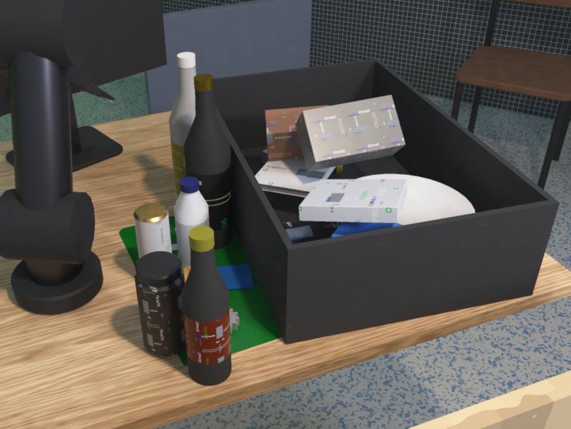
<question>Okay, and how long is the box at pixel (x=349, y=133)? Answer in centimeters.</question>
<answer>17.4</answer>
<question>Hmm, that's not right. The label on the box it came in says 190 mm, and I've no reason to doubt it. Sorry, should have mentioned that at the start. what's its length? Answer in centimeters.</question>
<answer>19</answer>
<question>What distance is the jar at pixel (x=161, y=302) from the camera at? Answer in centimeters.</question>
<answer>94.2</answer>
